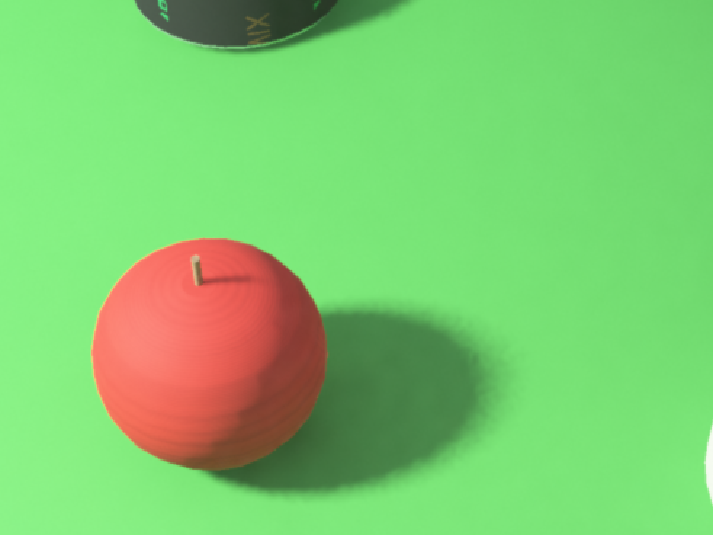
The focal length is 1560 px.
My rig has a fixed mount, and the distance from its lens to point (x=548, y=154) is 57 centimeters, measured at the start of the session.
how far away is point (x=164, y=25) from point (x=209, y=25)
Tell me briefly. I get 2.2 centimeters.
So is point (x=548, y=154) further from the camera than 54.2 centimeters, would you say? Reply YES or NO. YES.
